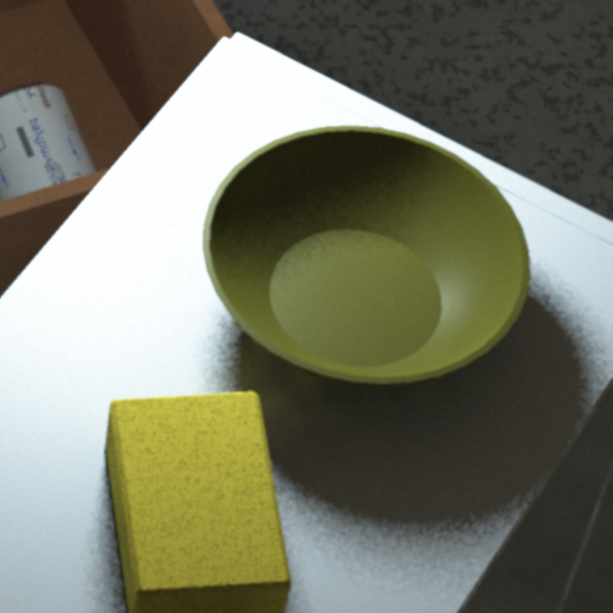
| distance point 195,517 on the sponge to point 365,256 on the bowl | 17.2 centimeters. |
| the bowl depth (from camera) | 117.8 centimeters. |
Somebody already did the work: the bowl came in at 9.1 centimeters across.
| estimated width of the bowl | 9.1 centimeters. |
